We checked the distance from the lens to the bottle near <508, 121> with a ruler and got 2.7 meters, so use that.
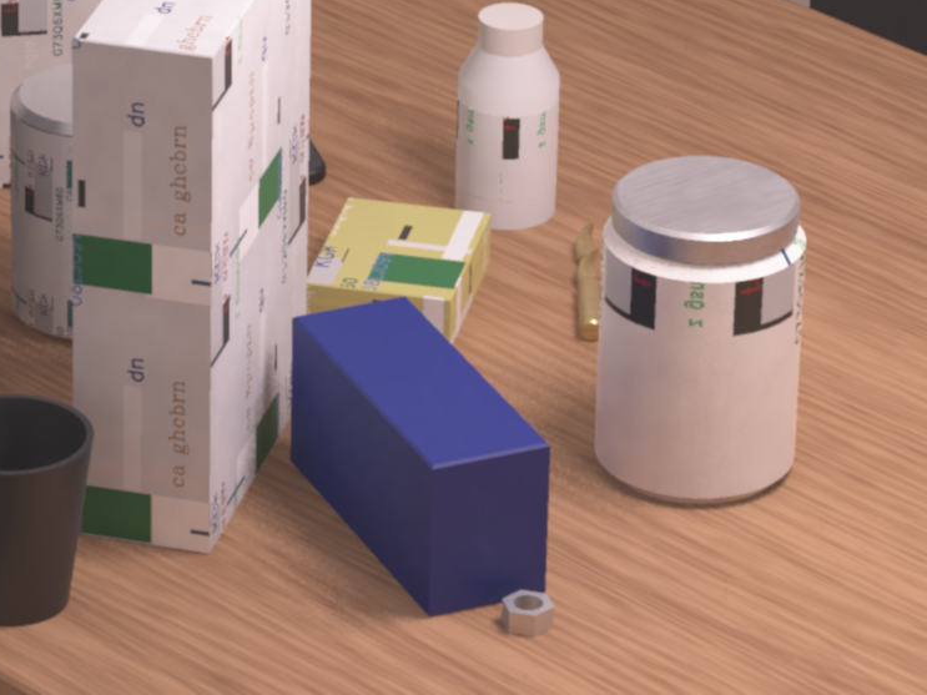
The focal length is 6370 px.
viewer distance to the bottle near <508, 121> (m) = 2.7
